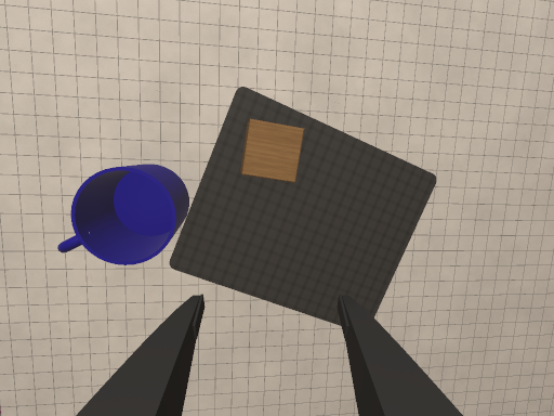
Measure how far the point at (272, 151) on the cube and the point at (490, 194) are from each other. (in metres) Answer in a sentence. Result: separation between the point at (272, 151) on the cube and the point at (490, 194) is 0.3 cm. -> It looks closer to 0.3 m, so I'd double-check that 0.3 cm.
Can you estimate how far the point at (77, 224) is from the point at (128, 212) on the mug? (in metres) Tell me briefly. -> Around 0.09 m.
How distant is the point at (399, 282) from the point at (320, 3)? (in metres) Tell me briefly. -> Just about 0.34 m.
